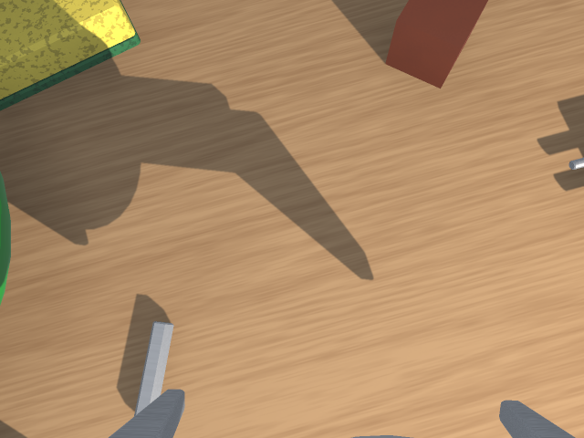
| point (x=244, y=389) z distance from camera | 7 inches |
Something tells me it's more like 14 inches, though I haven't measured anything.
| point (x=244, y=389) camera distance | 7 inches |
